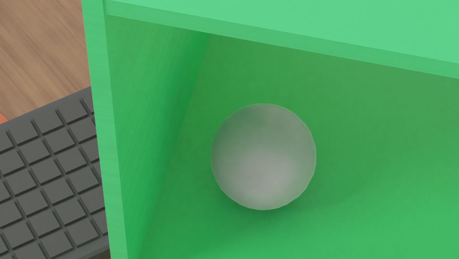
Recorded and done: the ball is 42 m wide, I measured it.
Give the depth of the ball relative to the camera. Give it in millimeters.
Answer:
Roughly 576 millimeters from the viewpoint.
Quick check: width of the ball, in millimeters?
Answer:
42 m can't be right. It looks like about 42 millimeters.
